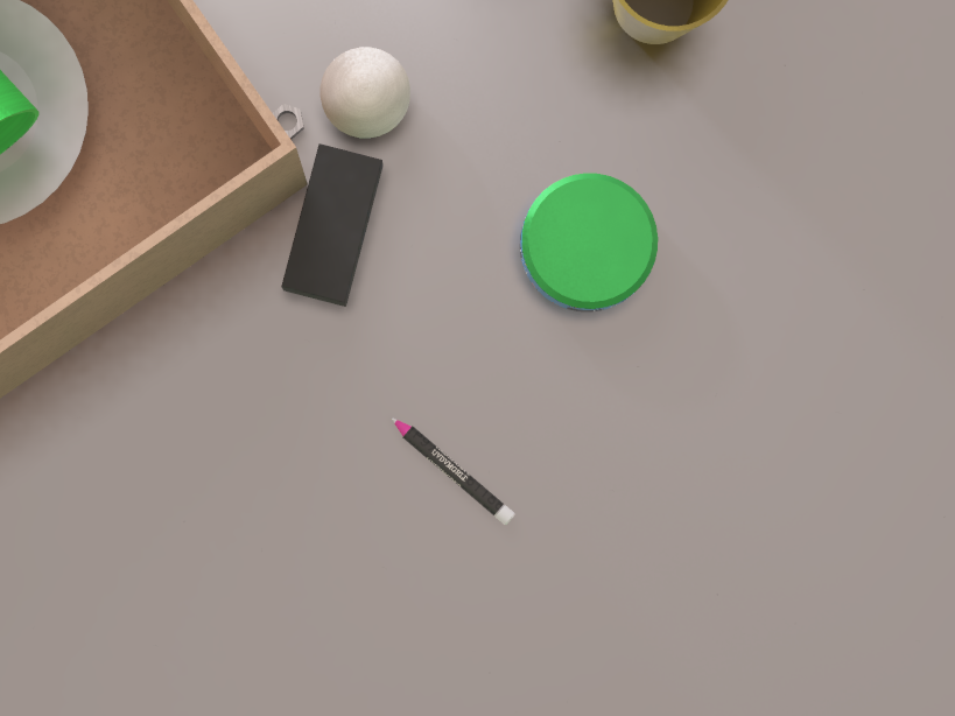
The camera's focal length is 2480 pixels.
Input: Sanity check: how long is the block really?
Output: 0.09 metres.
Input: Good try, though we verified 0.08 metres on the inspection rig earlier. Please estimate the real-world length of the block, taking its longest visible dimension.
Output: 0.08 metres.
